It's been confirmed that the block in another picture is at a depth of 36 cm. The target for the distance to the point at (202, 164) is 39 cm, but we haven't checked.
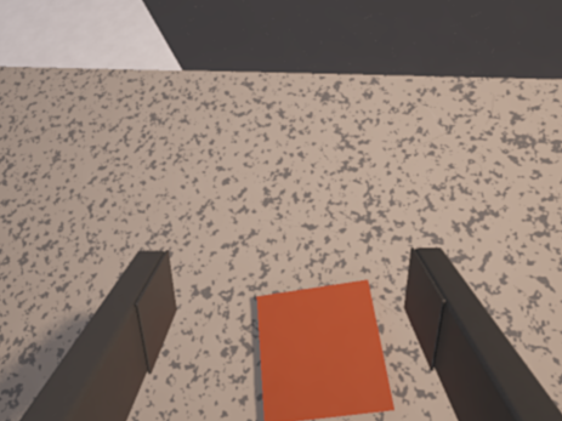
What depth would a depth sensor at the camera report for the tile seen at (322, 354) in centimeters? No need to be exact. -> 22 cm
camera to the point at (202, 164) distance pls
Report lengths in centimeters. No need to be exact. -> 30 cm
